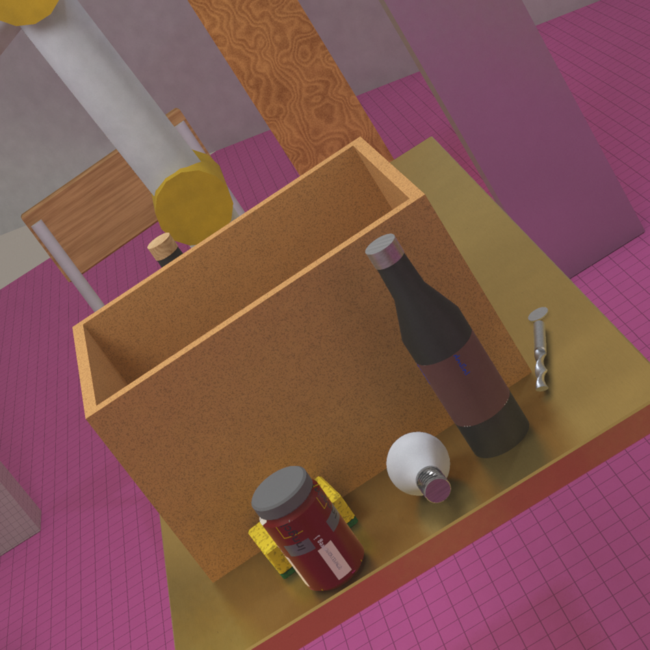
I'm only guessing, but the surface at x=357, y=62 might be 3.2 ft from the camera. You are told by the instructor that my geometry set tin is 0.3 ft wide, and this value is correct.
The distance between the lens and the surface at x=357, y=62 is 17.9 ft.
